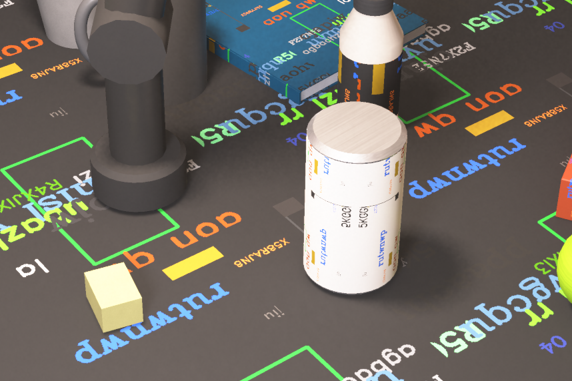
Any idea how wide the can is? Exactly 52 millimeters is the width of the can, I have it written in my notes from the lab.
52 millimeters

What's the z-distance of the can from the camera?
~787 millimeters

